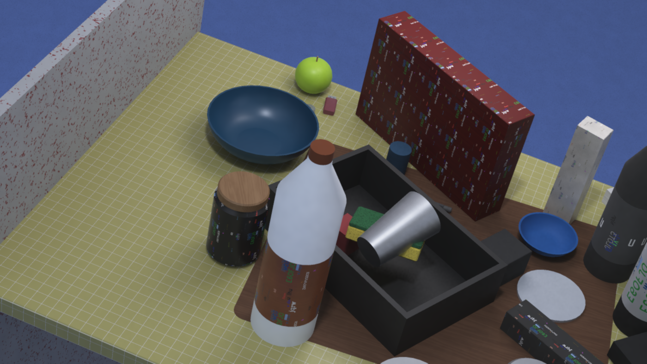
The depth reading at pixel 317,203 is 1.5 m.
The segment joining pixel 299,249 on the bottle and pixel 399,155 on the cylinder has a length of 0.4 m.
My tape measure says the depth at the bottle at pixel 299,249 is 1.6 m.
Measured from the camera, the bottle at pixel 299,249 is 1.6 m away.
